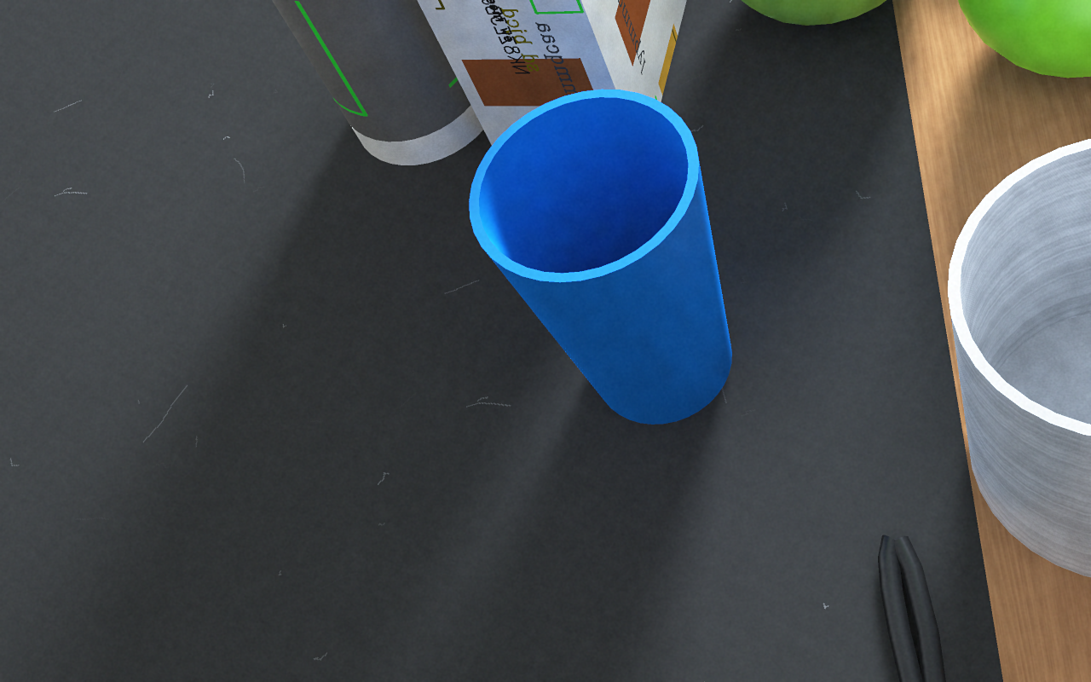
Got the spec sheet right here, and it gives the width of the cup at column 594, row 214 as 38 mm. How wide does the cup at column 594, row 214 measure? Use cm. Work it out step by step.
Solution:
Actual size = 3.8 cm, as given
So the width is 3.8 cm.
